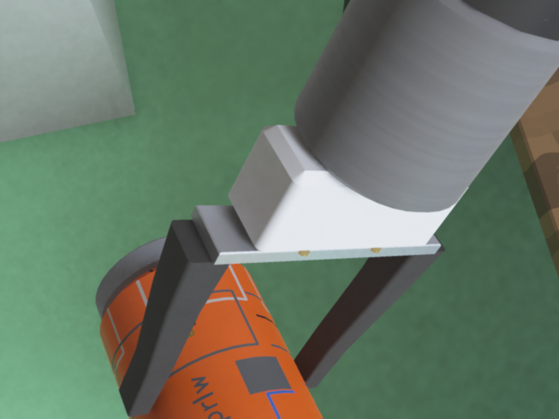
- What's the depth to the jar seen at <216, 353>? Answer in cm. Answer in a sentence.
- Measured from the camera, the jar seen at <216, 353> is 35.5 centimetres away.
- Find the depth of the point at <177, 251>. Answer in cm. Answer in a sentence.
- The distance from the camera to the point at <177, 251> is 28.7 centimetres.
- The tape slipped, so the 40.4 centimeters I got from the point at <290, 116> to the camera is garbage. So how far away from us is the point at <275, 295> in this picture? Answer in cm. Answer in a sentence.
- The distance from the camera to the point at <275, 295> is 151.1 centimetres.
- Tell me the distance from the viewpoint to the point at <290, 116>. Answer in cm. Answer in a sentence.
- The range from the camera to the point at <290, 116> is 162.1 centimetres.
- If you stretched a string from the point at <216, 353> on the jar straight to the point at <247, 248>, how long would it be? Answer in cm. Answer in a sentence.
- A string stretched from the point at <216, 353> on the jar to the point at <247, 248> would measure 8.3 centimetres.
